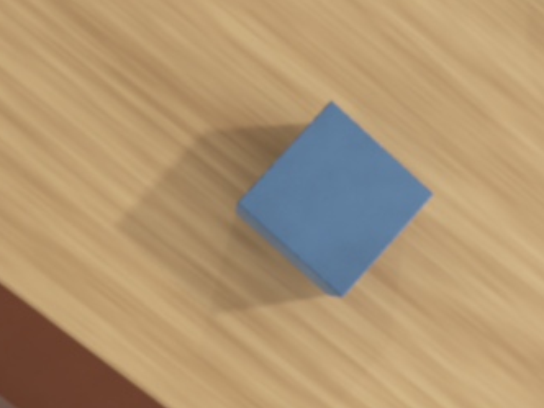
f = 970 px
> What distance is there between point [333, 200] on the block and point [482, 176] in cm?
9.2
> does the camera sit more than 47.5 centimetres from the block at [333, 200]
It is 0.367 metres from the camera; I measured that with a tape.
nope
